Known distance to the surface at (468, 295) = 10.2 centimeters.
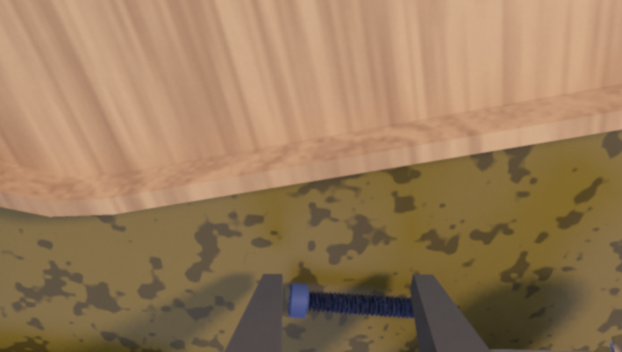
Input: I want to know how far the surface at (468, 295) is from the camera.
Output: 10.2 centimeters
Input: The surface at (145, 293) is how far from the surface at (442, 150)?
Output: ~6.1 centimeters
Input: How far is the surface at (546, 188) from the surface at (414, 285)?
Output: ~2.6 centimeters
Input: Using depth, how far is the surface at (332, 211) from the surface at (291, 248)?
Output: ~1.1 centimeters
